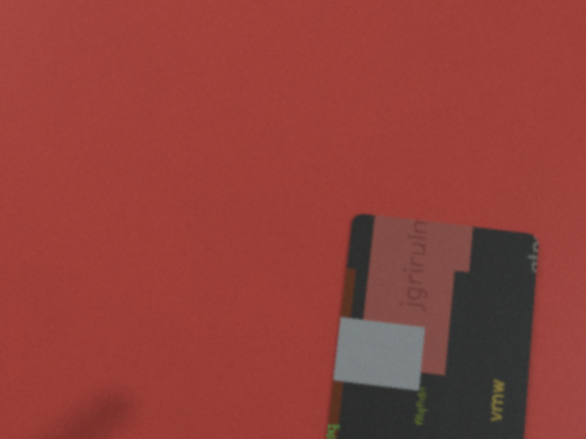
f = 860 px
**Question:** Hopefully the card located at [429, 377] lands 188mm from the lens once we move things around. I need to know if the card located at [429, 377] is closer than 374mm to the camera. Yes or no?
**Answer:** yes

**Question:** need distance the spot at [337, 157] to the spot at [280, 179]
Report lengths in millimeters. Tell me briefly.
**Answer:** A string stretched from the spot at [337, 157] to the spot at [280, 179] would measure 18mm.

